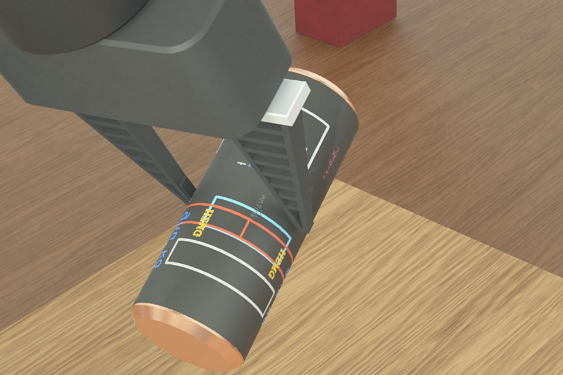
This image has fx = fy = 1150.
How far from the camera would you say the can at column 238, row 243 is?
47.9 centimeters

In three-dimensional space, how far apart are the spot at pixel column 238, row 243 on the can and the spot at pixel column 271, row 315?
44.4 centimeters

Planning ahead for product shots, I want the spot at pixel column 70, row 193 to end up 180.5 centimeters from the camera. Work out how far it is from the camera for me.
265.5 centimeters

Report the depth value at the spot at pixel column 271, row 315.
91.6 centimeters

